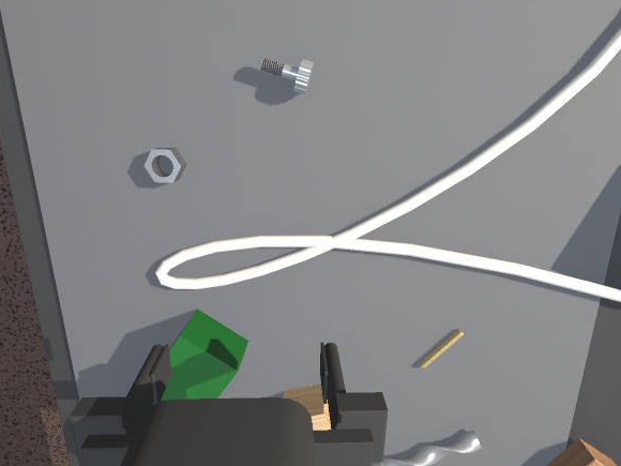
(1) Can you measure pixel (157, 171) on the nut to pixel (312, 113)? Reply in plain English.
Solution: Close to 8.2 centimeters.
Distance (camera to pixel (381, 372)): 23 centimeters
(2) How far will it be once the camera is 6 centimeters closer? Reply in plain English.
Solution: That comes to 17 centimeters.
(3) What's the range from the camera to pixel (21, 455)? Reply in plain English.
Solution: Depth: 124 centimeters.
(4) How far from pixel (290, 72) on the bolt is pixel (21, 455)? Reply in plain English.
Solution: Straight line: 158 centimeters.
